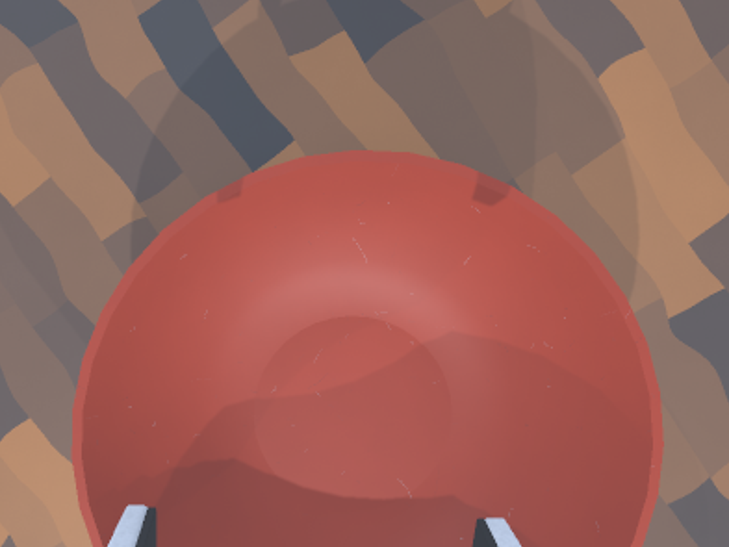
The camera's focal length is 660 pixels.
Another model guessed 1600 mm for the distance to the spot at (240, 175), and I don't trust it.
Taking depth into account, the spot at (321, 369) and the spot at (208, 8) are 133 mm apart.
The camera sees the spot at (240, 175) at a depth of 237 mm.
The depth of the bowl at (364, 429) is 237 mm.
